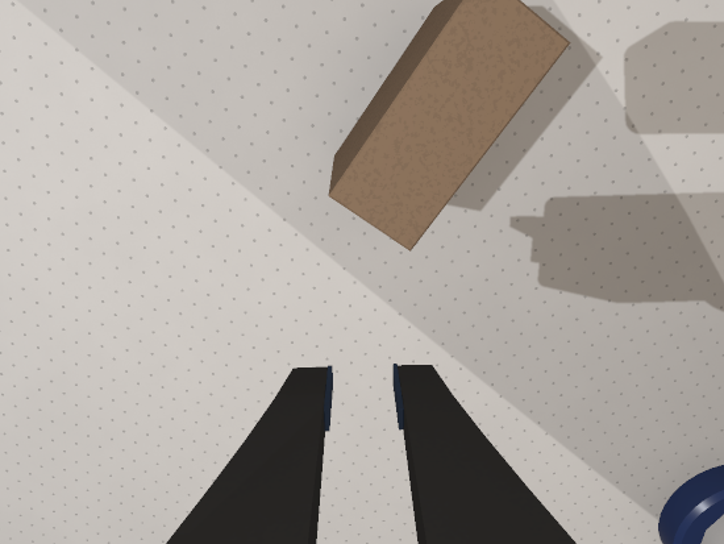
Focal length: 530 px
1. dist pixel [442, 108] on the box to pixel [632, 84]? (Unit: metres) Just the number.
0.145
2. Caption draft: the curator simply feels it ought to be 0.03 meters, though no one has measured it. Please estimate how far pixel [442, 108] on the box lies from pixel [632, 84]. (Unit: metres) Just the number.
0.145
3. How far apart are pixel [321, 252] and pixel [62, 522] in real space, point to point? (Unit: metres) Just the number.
0.258
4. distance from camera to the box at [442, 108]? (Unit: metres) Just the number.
0.17
